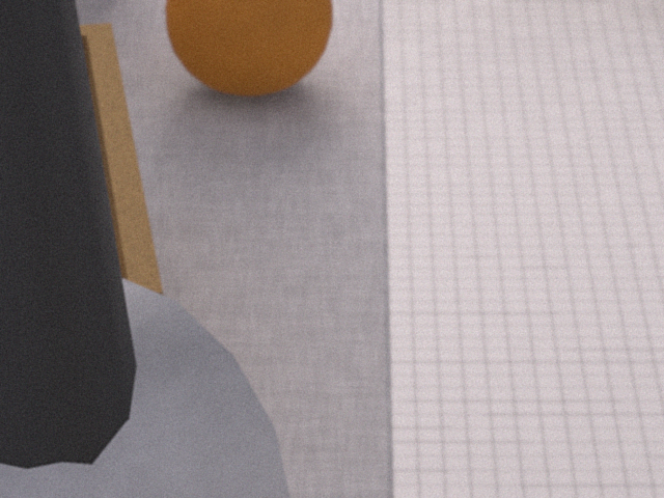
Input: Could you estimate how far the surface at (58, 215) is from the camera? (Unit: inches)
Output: 18.1 inches
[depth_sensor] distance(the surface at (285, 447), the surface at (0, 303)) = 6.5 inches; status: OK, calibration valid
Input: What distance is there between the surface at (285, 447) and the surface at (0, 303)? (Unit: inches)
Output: 6.5 inches
